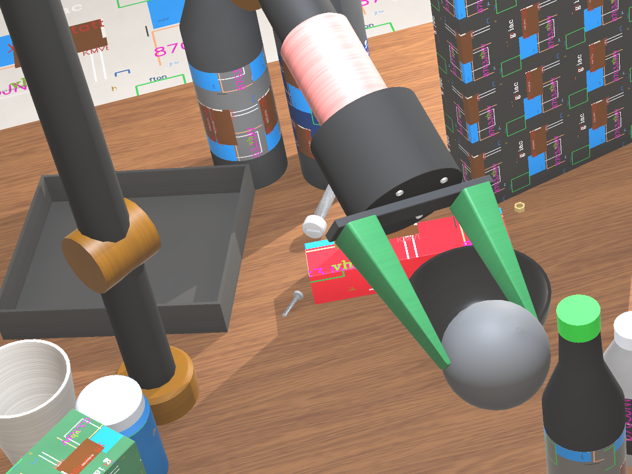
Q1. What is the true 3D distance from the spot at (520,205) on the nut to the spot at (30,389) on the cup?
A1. about 502 millimetres

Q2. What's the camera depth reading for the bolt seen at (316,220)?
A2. about 1491 millimetres

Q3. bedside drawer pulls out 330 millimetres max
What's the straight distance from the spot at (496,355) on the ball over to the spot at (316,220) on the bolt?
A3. about 613 millimetres

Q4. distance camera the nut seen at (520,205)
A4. about 1492 millimetres

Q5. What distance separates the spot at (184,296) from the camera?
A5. about 1466 millimetres

